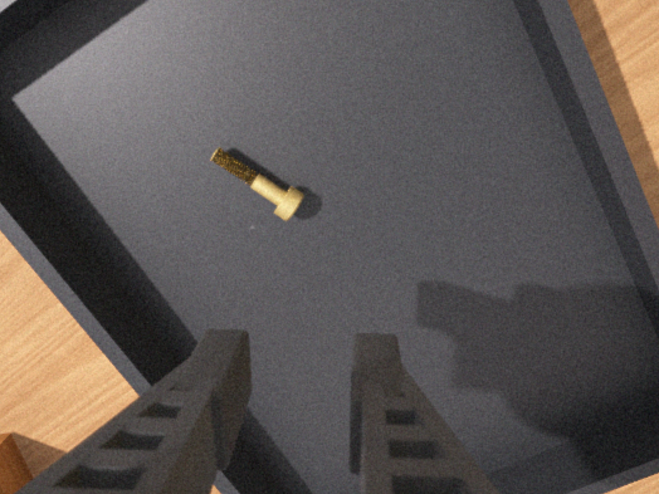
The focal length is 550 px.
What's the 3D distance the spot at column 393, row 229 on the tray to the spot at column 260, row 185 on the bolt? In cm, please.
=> Around 4.2 cm.
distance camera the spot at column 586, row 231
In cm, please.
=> Around 16.4 cm.
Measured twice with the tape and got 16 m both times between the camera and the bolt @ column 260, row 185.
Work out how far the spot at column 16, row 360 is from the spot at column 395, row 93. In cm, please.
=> Around 16.1 cm.
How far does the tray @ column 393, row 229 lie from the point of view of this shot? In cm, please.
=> Around 16.8 cm.
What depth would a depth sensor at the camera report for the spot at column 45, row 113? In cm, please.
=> Around 16.3 cm.
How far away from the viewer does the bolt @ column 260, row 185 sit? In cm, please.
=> That 16 m doesn't fit this picture. I'd estimate 15.9 cm.
